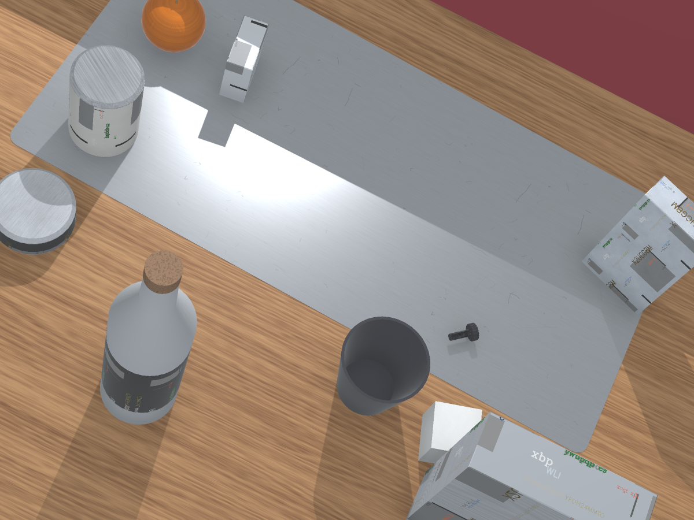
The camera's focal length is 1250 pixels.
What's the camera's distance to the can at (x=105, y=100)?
1239 millimetres.
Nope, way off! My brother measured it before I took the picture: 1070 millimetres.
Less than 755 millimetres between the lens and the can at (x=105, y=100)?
no
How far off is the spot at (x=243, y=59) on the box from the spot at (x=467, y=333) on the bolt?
326 millimetres
